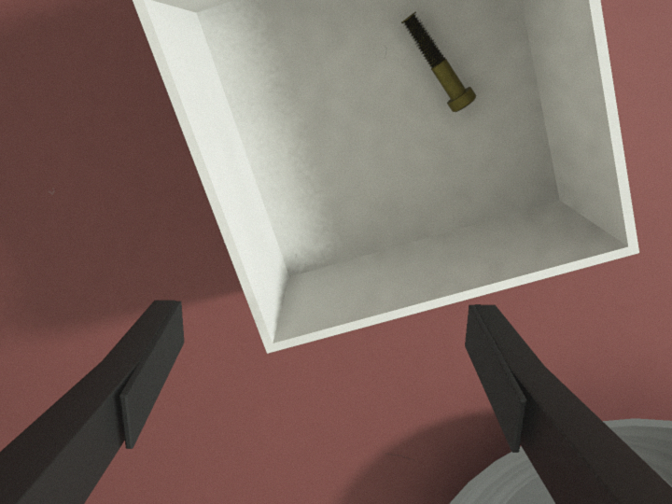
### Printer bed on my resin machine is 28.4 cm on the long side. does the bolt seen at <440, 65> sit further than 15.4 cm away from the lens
Yes.

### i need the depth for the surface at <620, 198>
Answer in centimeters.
Around 15.8 cm.

